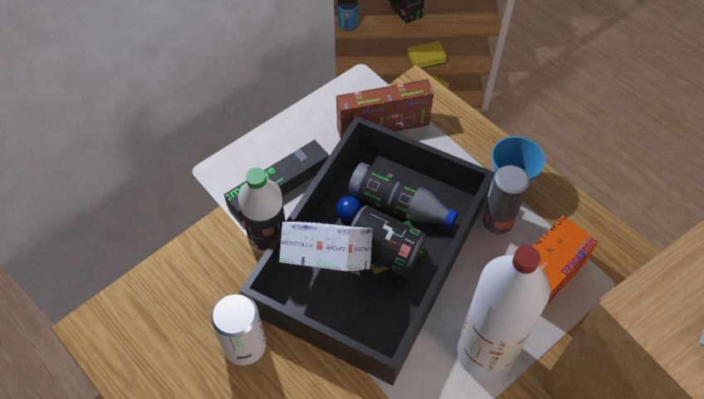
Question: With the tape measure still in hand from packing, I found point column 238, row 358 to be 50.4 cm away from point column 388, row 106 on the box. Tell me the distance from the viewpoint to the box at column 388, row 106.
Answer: 126.1 cm from the camera.

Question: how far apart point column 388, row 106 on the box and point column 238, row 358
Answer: Based on your figure, 50.4 cm.

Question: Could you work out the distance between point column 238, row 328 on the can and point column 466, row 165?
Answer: 46.7 cm

